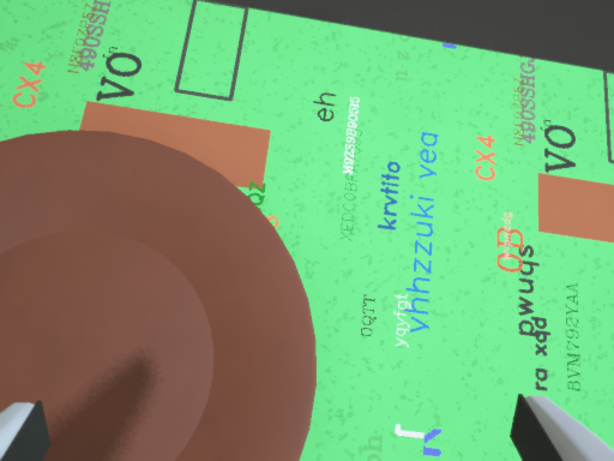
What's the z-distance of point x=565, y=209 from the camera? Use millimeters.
322mm or so.
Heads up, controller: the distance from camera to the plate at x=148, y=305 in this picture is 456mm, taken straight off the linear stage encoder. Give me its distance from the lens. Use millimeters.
That's given as 456mm.
